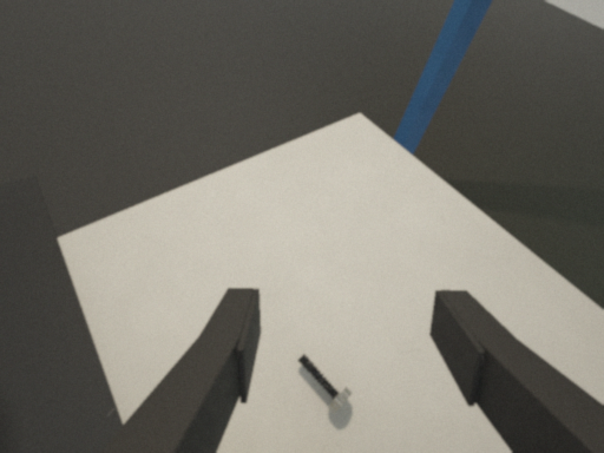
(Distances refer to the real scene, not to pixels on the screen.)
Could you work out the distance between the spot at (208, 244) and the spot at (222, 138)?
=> 151.7 cm
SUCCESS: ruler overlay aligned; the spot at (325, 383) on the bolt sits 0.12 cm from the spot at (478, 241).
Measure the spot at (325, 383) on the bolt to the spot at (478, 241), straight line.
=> It looks closer to 17.1 cm, so I'd double-check that 0.12 cm.
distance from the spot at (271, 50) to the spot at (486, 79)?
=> 141.9 cm
